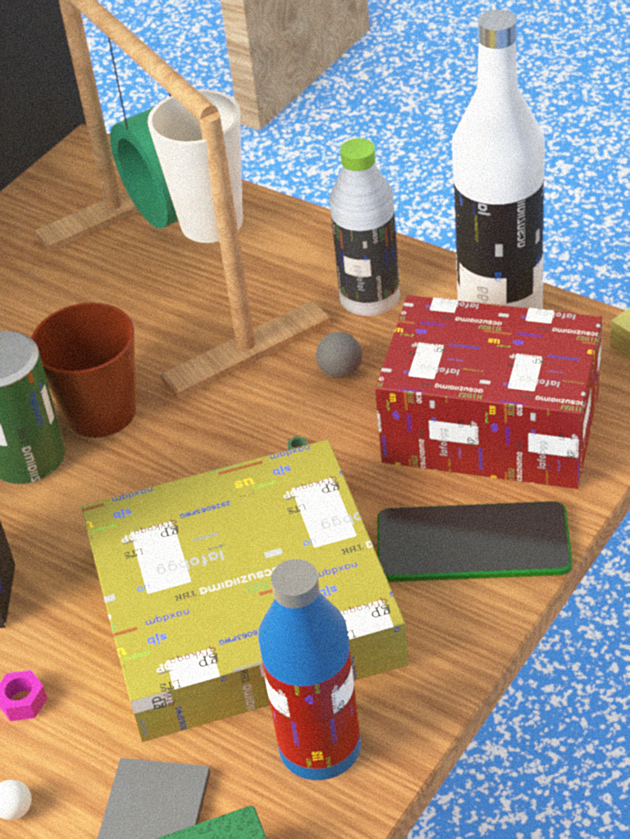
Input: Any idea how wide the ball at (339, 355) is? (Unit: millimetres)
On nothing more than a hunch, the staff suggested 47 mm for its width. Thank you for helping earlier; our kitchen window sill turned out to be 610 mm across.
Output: It measures about 39 millimeters.
